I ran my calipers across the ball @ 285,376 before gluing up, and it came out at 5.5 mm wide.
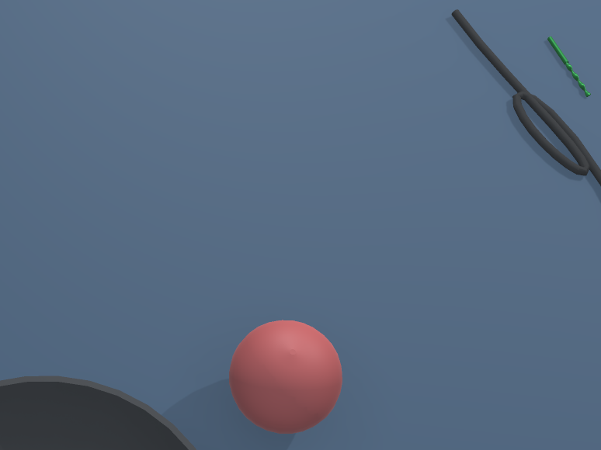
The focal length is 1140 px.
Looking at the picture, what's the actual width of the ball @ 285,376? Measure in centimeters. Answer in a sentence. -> Roughly 5.5 centimeters. The 5.5 mm figure must have the wrong number or unit.
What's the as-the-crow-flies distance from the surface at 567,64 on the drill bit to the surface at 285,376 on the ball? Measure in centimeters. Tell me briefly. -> About 32 centimeters apart.
